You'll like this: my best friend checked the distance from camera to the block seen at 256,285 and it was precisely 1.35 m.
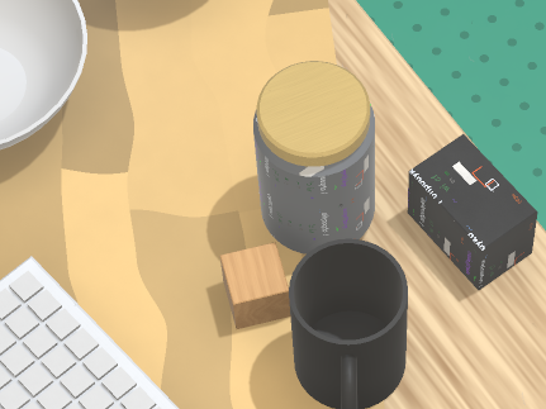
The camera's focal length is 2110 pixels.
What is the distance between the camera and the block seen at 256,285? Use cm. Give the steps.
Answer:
Distance ≈ 135.0 cm (your figure)
So the depth is 135.0 cm.
